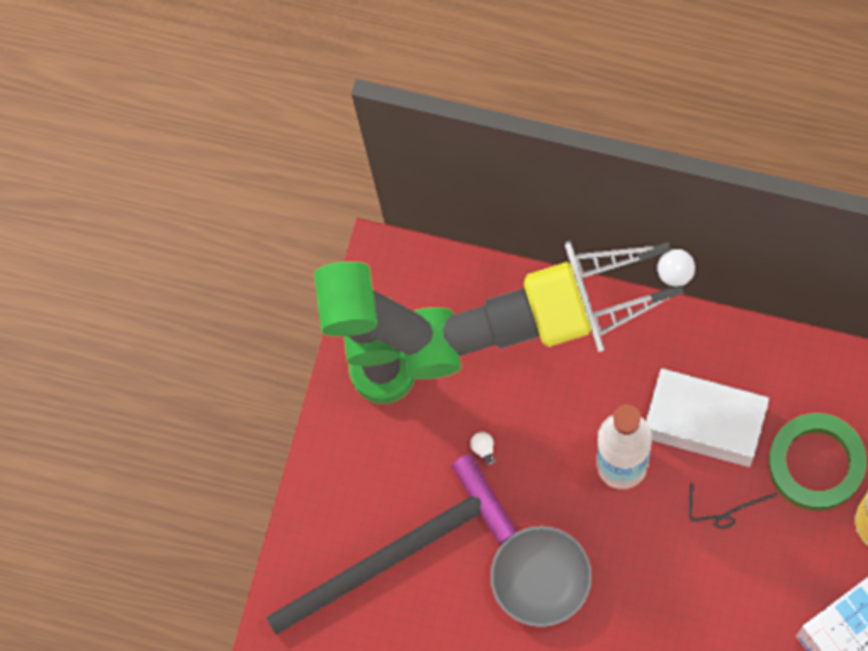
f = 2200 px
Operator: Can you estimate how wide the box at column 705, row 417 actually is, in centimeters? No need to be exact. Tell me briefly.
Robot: Roughly 8 cm.
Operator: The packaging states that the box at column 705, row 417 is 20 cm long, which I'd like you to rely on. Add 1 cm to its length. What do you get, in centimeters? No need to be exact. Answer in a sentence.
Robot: Going by the figure you gave, it's 21 cm.
